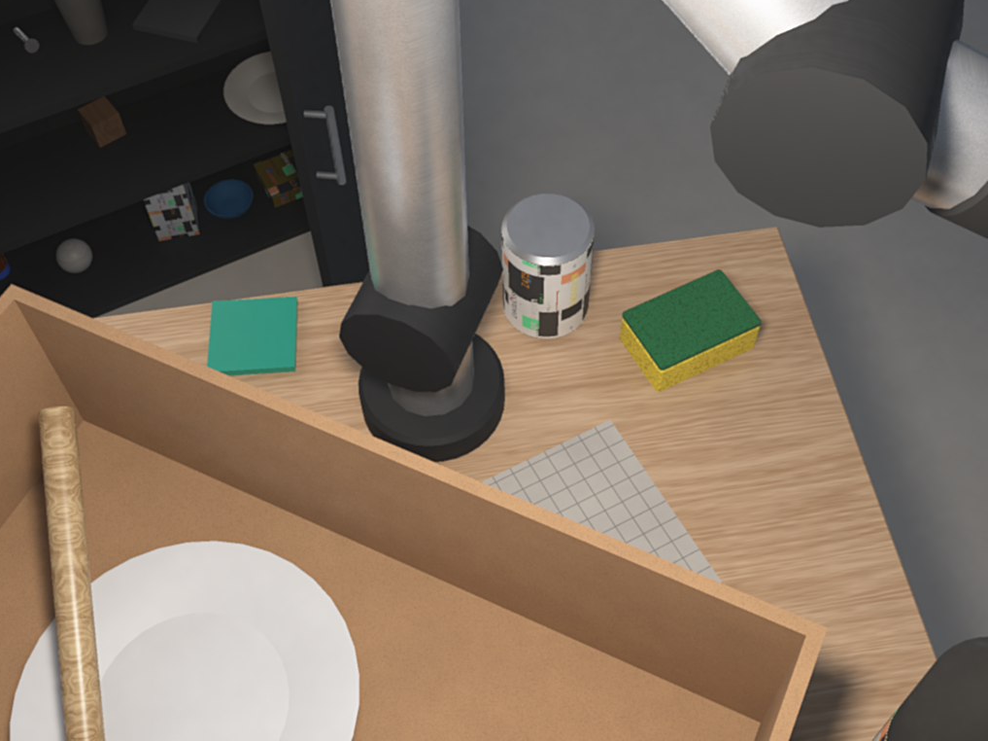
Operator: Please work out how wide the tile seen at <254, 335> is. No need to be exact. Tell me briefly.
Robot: About 7 centimetres across.
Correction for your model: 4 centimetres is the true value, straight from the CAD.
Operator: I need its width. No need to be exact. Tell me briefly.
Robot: 4 centimetres wide.
